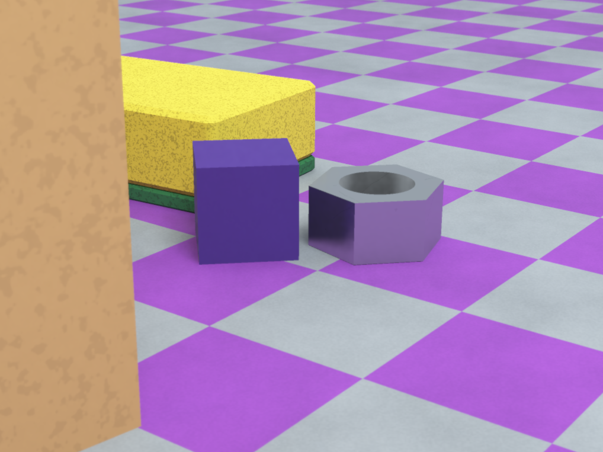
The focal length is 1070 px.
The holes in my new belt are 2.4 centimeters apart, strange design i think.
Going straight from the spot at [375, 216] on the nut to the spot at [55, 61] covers 14.5 centimeters.
